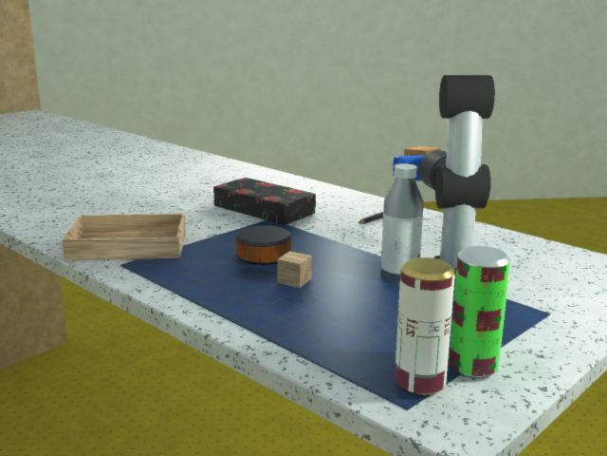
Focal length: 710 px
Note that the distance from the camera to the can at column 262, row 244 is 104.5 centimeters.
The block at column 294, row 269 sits 97.6 centimeters from the camera.
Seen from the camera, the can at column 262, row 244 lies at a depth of 104.5 centimeters.
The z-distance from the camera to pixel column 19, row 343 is 242.6 centimeters.
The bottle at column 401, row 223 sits 96.6 centimeters from the camera.
